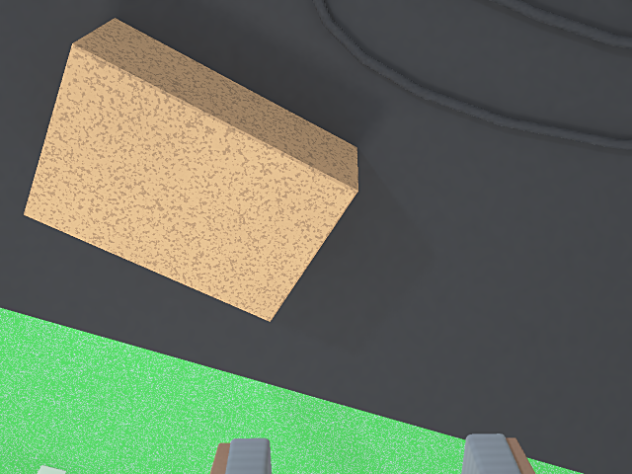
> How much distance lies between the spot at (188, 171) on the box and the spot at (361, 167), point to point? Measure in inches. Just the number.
2.9
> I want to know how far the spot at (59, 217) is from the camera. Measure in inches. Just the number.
8
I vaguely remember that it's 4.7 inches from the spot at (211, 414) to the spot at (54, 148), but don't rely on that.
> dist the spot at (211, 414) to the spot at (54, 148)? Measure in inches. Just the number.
48.8
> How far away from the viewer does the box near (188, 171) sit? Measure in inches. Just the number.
7.5
